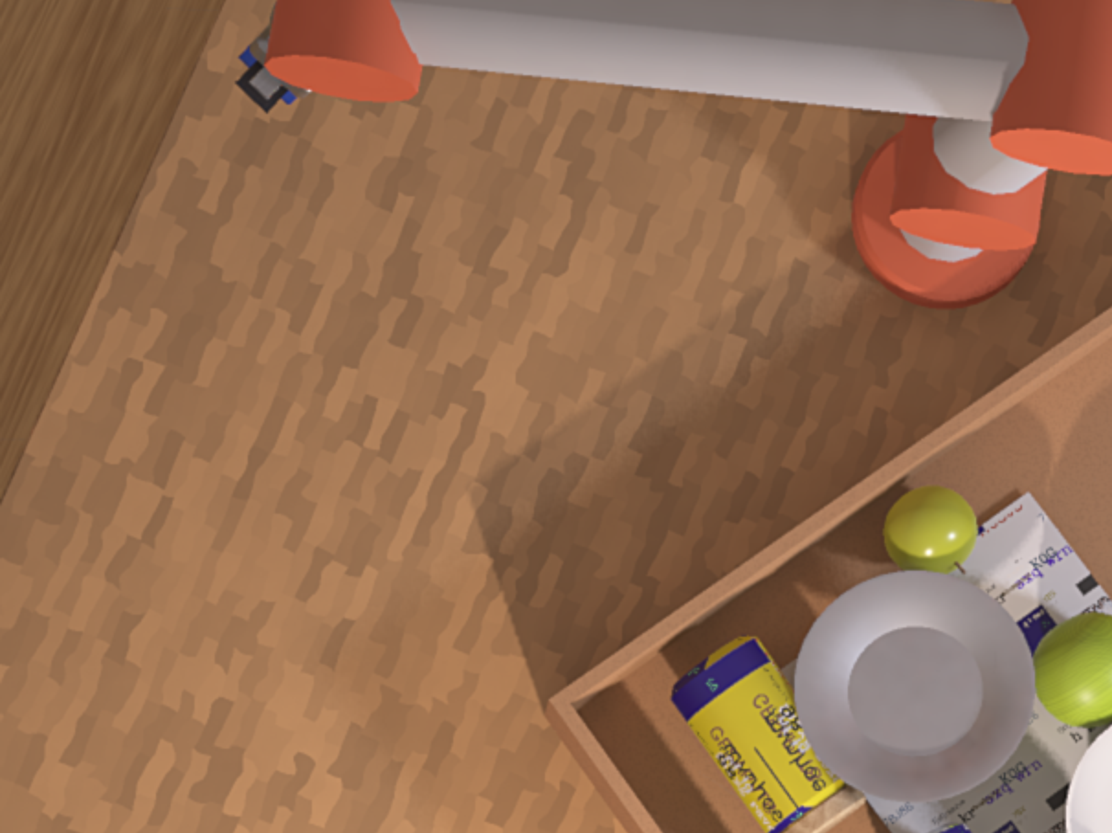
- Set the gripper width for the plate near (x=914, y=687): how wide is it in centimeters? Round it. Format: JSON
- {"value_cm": 15}
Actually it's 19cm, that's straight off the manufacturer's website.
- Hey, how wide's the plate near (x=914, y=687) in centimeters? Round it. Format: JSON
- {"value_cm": 19}
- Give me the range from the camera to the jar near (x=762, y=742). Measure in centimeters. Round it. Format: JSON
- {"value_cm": 473}
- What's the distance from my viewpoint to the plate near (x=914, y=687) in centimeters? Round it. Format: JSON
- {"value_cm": 476}
